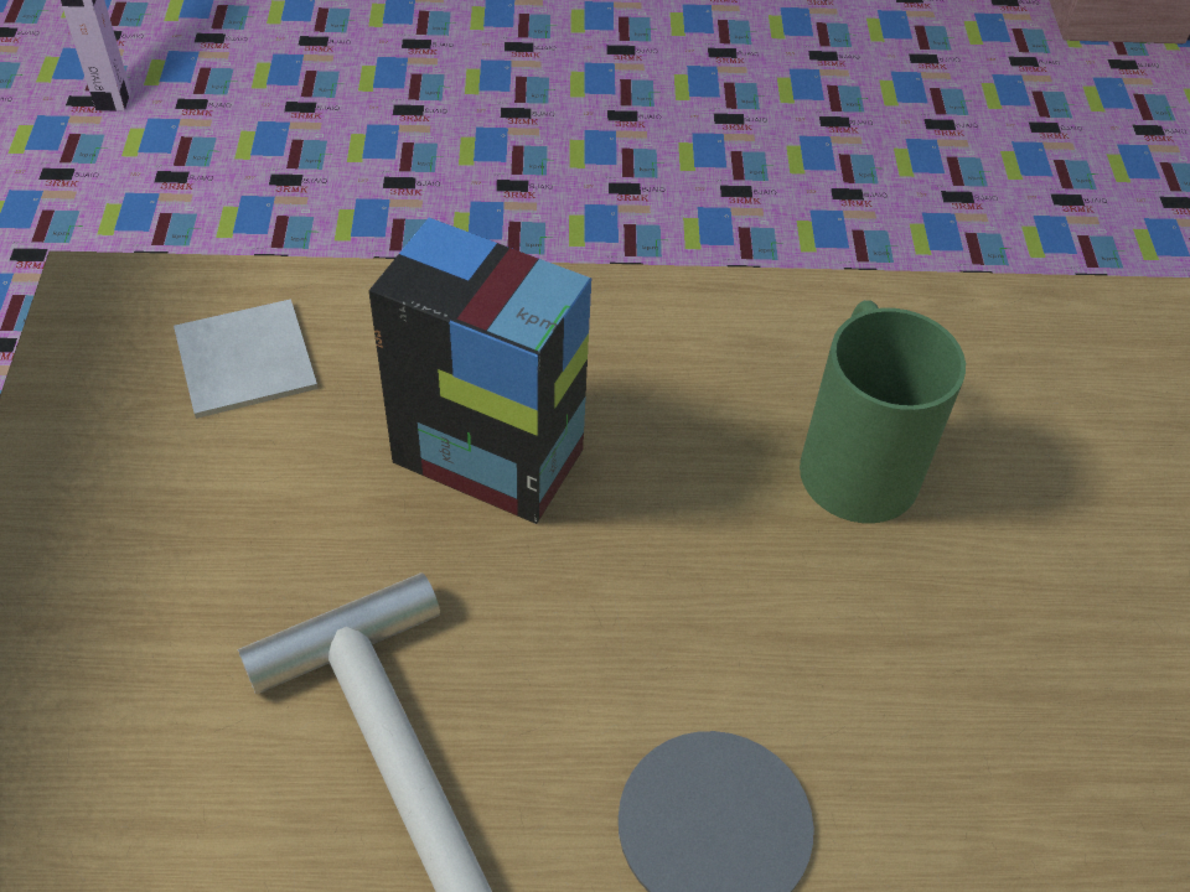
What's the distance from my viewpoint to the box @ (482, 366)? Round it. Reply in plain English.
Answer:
Seen from the camera, the box @ (482, 366) lies at a depth of 28 inches.
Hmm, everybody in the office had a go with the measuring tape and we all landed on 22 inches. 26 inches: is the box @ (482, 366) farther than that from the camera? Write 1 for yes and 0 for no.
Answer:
0
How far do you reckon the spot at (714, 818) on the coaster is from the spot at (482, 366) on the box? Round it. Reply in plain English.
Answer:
Measured in 3D, the distance from the spot at (714, 818) on the coaster to the spot at (482, 366) on the box is 8 inches.
